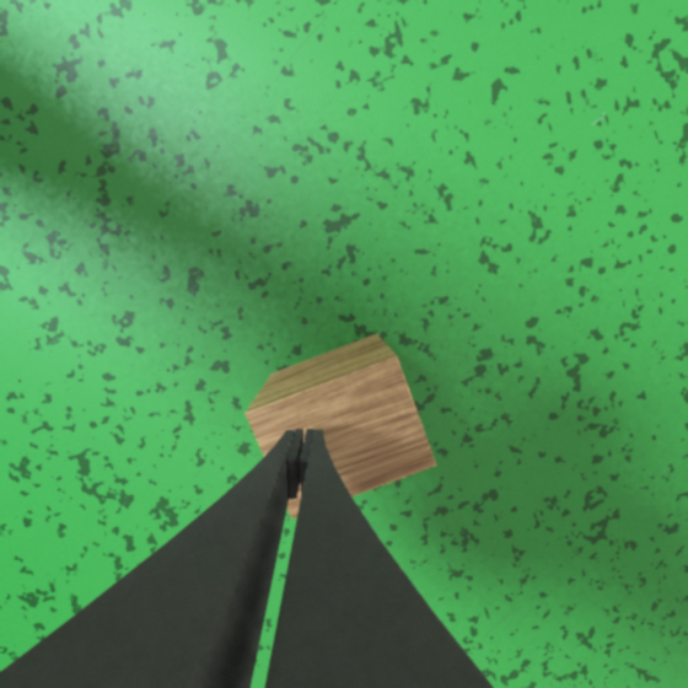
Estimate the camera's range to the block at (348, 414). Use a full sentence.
The distance between the lens and the block at (348, 414) is 12.2 centimeters.
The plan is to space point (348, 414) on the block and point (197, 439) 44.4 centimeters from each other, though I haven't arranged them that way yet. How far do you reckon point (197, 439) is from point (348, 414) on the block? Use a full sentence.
In the real scene, point (348, 414) on the block and point (197, 439) are separated by 9.5 centimeters, point to point.
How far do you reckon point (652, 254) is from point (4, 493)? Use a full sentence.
In the real scene, point (652, 254) and point (4, 493) are separated by 32.5 centimeters, point to point.
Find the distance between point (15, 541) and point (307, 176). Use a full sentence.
The 3D distance between point (15, 541) and point (307, 176) comes to 22.4 centimeters.
